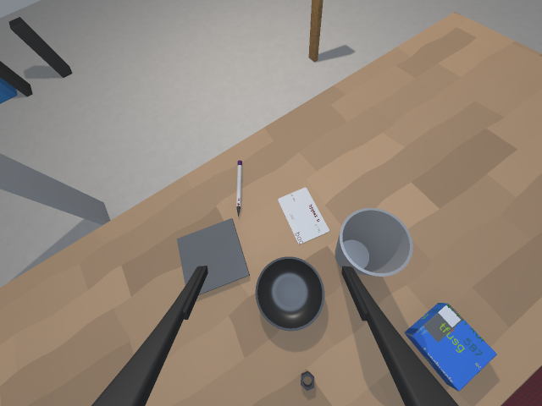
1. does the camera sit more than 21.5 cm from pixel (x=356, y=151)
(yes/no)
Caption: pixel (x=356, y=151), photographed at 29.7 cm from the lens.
Yes
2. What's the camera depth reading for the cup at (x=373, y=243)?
22.7 cm
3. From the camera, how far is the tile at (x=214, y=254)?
25.9 cm
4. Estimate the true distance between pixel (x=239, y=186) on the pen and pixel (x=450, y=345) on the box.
26.6 cm
